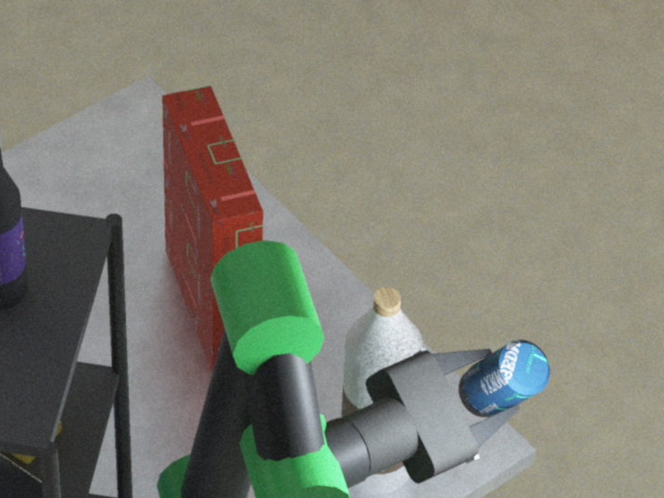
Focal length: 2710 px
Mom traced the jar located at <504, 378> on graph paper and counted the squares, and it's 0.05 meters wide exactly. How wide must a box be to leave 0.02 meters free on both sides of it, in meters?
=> 0.09
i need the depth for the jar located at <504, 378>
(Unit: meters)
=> 2.37
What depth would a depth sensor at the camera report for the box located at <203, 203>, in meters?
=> 2.57
